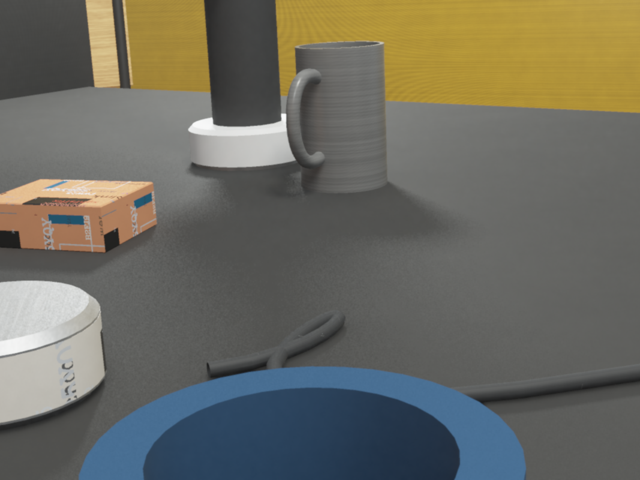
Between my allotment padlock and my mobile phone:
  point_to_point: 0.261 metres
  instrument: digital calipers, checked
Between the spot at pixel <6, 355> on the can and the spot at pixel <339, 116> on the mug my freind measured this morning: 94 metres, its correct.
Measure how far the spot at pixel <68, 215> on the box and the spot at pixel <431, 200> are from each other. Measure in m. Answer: About 0.255 metres.
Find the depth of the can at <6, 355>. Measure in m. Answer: About 0.349 metres.
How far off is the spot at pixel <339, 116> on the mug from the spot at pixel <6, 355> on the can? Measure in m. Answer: I think there's been a mix-up: it looks like 0.403 metres, not 94 metres.
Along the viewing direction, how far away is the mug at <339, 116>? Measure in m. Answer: About 0.707 metres.
